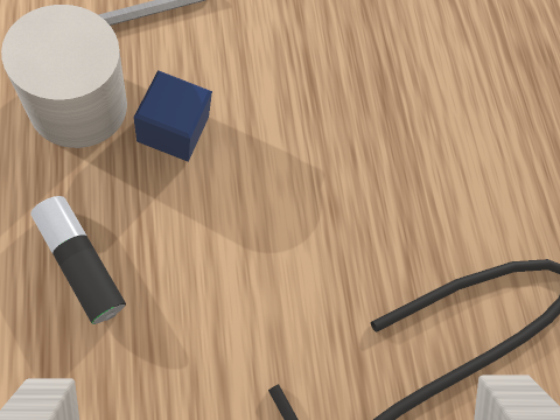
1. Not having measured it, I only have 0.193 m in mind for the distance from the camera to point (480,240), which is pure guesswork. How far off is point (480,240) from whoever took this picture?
0.245 m
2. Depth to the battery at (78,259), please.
0.194 m
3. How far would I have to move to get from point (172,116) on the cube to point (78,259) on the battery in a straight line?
0.066 m
